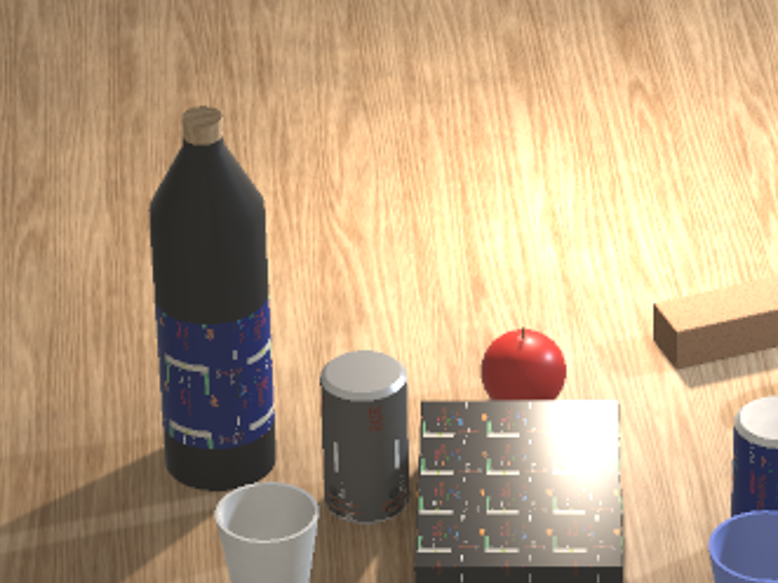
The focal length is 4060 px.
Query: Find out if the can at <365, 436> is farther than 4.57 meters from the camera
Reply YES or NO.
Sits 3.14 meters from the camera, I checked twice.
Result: NO
